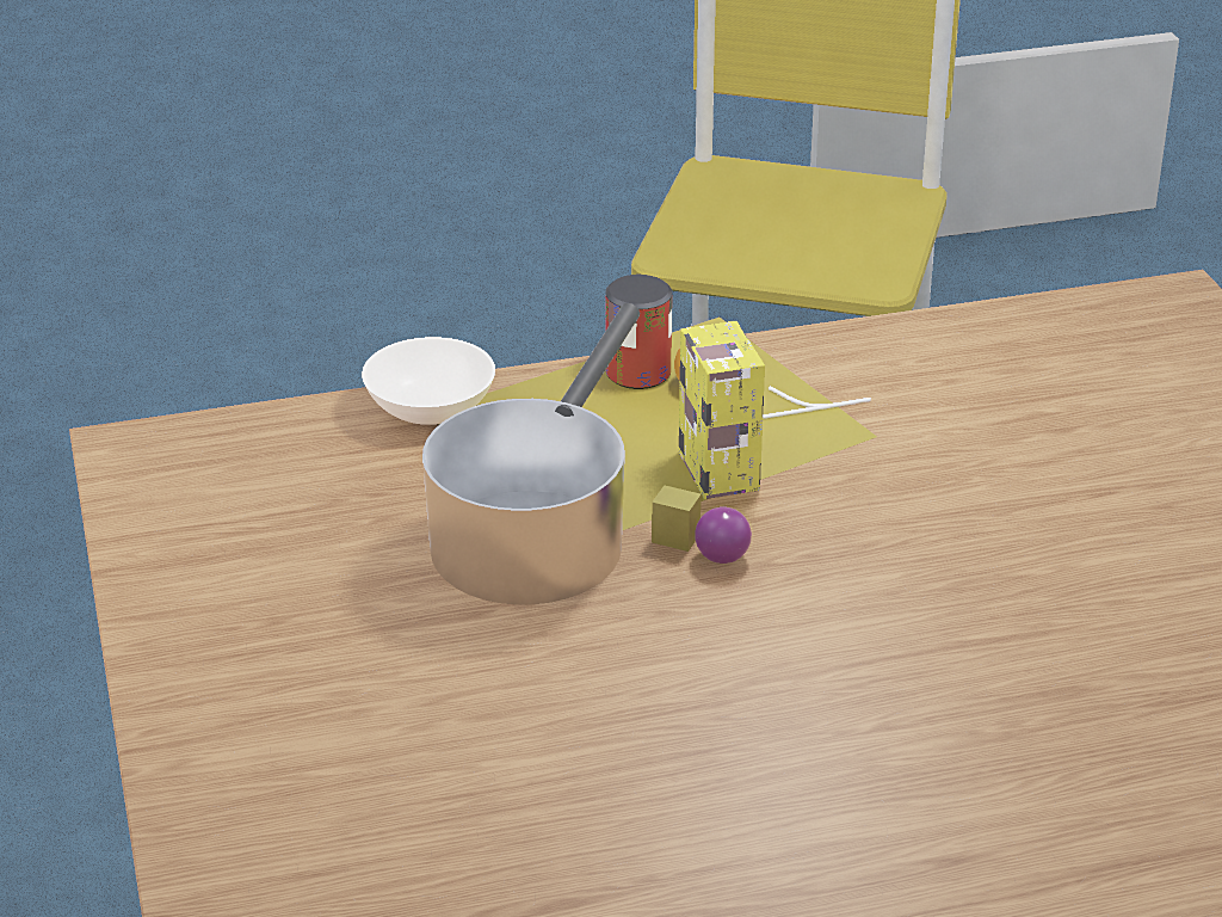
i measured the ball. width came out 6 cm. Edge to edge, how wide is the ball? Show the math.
Actual size = 6.0 cm (from the question)
No estimate is needed, so the answer is 6.0 cm.
